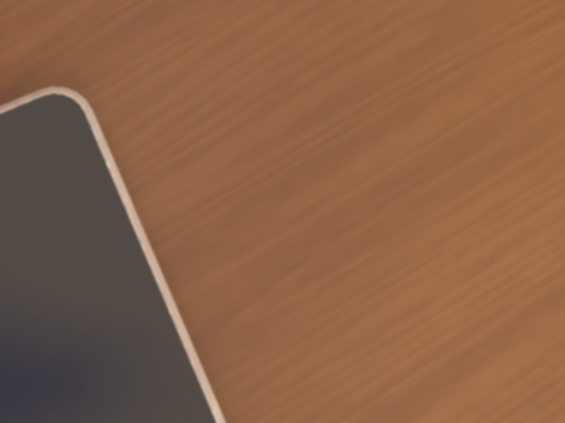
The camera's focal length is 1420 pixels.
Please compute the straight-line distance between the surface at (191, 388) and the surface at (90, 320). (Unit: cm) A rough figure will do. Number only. 3
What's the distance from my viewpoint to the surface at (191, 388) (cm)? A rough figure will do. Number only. 34
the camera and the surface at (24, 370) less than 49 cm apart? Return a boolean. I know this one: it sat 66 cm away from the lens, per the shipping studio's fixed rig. false
